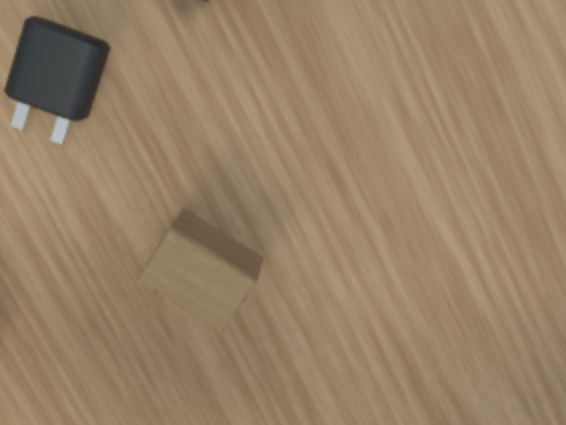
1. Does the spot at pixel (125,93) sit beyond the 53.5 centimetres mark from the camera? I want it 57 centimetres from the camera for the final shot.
No
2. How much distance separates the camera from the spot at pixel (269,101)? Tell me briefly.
Estimated at 42.1 centimetres.
